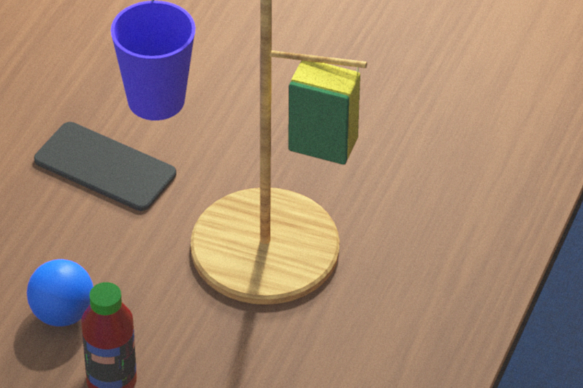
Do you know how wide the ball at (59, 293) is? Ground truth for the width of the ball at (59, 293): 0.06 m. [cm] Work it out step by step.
Actual size: about 6.0 cm (as stated)
There's nothing to calculate: the width is 6.0 cm.
